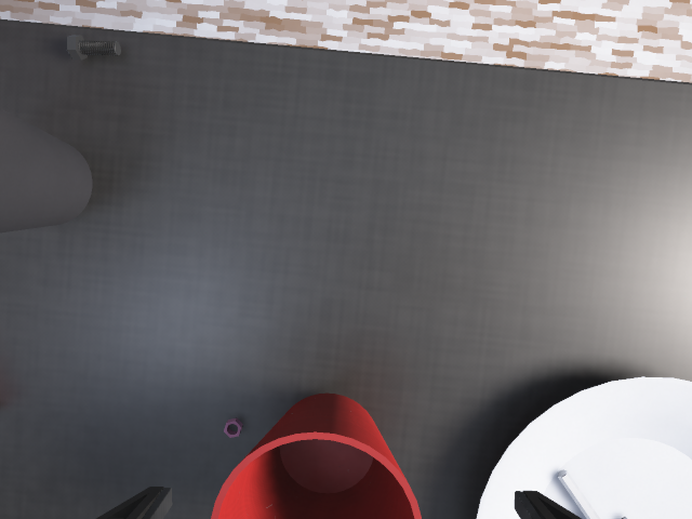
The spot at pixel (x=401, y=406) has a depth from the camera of 296 mm.
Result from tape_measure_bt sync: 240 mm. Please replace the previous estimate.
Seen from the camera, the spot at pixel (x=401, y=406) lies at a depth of 240 mm.
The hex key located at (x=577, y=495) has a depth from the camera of 233 mm.
